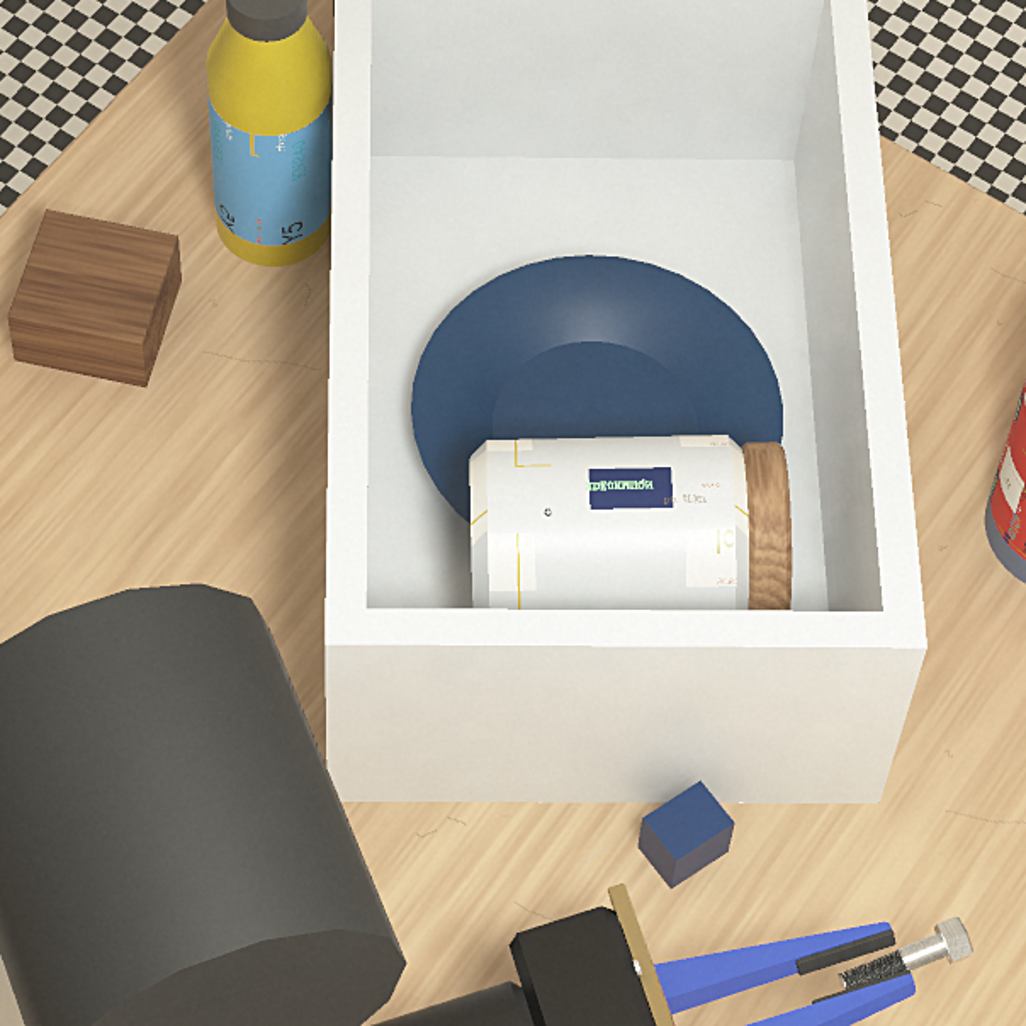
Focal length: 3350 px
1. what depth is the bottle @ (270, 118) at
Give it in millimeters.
1252
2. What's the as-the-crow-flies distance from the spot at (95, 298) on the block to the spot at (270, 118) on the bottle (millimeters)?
101
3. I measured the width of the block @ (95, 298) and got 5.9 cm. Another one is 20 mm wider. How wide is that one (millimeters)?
79
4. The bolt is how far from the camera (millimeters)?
1051
